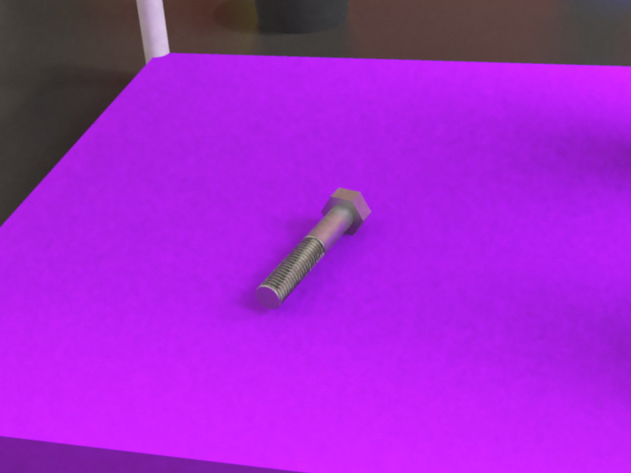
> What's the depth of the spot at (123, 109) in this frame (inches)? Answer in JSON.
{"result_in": 15.1}
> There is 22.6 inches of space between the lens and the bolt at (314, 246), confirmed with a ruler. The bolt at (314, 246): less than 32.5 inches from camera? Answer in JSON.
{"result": true}
